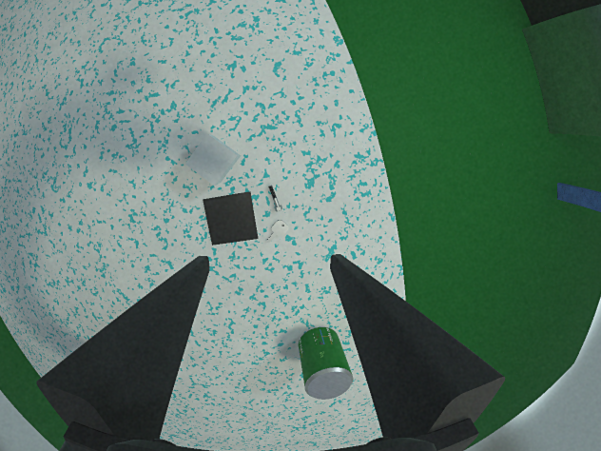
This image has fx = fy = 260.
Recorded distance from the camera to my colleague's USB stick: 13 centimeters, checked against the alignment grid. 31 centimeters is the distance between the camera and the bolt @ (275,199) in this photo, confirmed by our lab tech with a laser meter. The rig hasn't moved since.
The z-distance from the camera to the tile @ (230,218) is 31 centimeters.
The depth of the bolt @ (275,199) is 31 centimeters.
